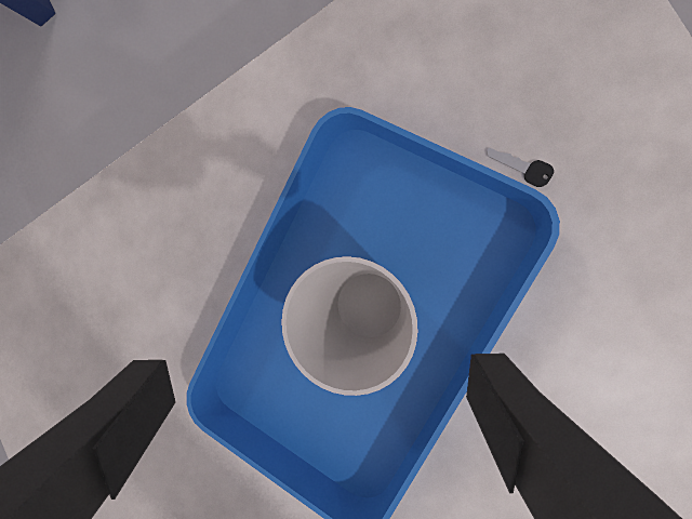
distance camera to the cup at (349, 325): 0.3 metres
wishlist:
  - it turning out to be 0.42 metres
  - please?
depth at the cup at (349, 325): 0.3 metres
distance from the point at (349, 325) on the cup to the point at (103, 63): 1.47 metres
